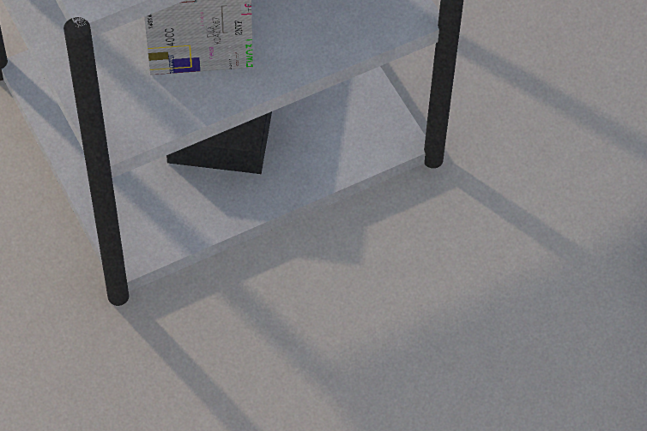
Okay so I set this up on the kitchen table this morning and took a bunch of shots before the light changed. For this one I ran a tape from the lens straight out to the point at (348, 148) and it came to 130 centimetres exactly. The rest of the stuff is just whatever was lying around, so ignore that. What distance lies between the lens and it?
130 centimetres.
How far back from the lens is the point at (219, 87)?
115.6 centimetres.
